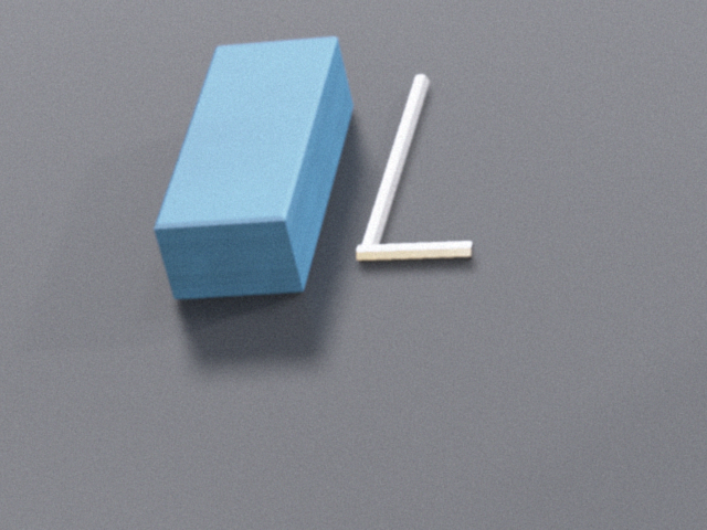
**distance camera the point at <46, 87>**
0.843 m.

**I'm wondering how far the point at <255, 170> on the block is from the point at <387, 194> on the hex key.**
0.037 m.

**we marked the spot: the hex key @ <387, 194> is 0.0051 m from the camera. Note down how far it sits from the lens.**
Roughly 0.761 m. The 0.0051 m figure must have the wrong number or unit.

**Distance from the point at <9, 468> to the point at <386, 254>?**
0.11 m.

